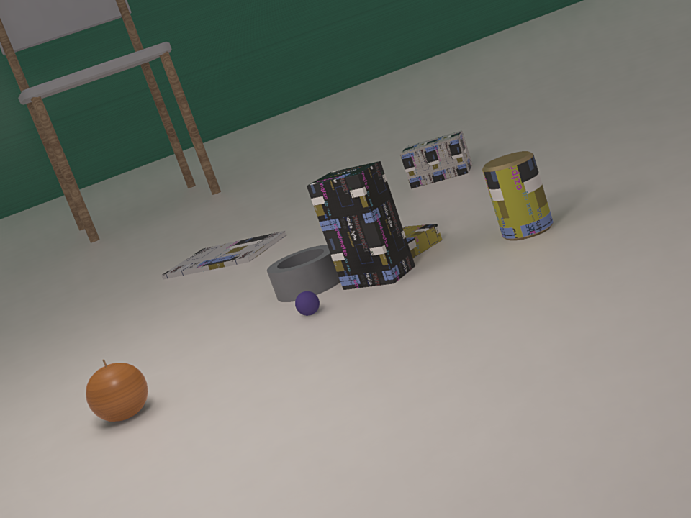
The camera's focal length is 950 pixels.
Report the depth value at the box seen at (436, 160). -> Roughly 1.889 meters
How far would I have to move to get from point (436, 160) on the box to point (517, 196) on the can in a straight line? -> Roughly 0.599 meters
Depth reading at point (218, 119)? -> Roughly 4.772 meters
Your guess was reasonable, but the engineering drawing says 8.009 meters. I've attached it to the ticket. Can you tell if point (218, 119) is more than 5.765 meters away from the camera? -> Yes
